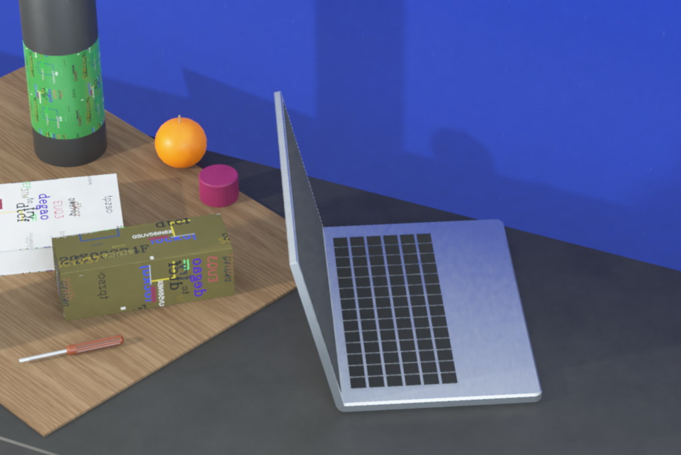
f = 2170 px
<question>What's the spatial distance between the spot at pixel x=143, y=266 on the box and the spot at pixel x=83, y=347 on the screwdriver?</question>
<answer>0.11 m</answer>
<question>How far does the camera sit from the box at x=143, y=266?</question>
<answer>2.34 m</answer>
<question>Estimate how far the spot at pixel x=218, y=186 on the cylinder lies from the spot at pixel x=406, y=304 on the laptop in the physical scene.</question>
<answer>0.29 m</answer>
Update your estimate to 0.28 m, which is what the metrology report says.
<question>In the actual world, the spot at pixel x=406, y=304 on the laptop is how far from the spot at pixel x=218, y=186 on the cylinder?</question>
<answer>0.28 m</answer>
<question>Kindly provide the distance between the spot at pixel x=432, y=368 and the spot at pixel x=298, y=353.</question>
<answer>0.14 m</answer>
